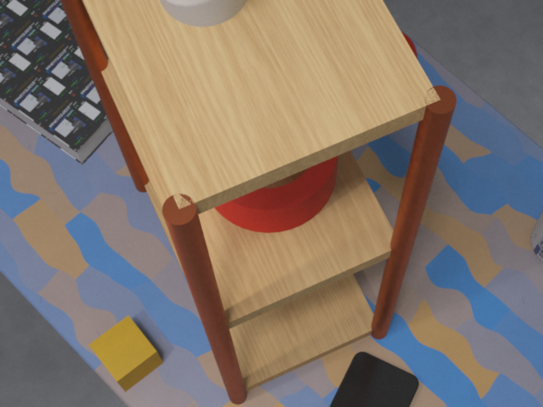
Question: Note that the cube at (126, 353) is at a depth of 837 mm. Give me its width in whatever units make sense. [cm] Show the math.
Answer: Distance = 83.7 cm, as given
Edge pixels: (107, 368), (146, 338)
Size in pixels = √((146 - 107)² + (368 - 338)²) = 49 px
Focal length ≈ 960 px
True size = distance · size in pixels / focal length = 83.7 · 49 / 960 = 4.3 cm
